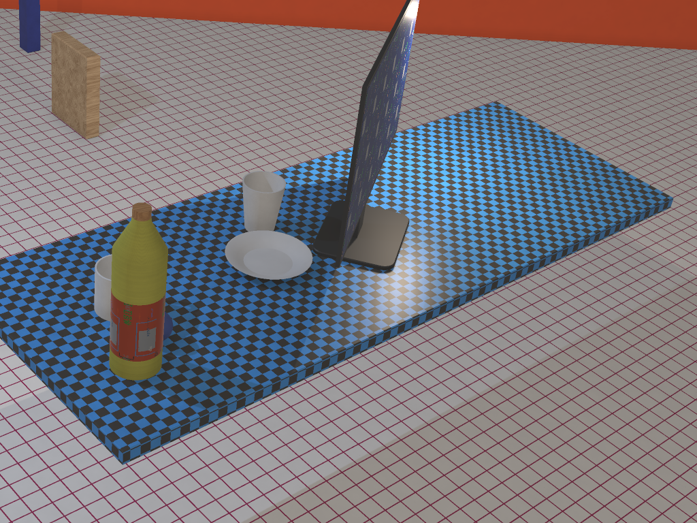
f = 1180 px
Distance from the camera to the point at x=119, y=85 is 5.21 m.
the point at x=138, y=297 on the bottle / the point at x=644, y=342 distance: 2.3 m.
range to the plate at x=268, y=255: 2.88 m.
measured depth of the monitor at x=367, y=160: 2.71 m.
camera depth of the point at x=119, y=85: 5.21 m.
